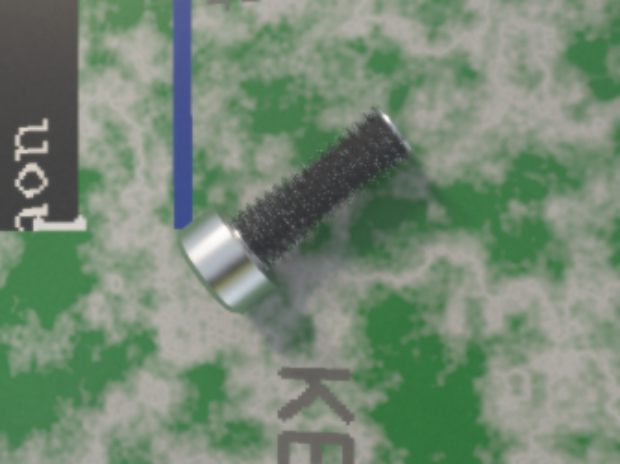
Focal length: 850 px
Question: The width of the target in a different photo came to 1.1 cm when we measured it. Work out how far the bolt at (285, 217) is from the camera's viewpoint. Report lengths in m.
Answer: 0.144

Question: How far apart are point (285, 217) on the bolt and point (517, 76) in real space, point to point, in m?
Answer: 0.049

